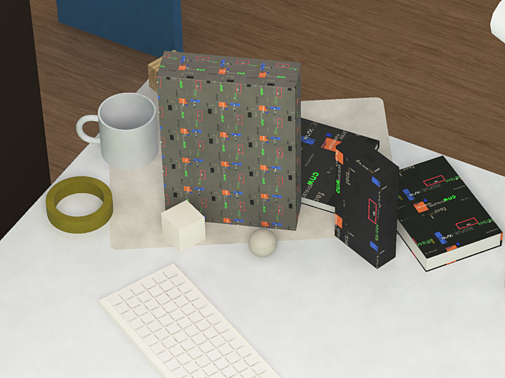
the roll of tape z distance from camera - 3.09 metres
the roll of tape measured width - 0.1 metres
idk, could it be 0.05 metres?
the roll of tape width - 0.1 metres
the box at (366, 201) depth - 2.97 metres
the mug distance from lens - 3.15 metres
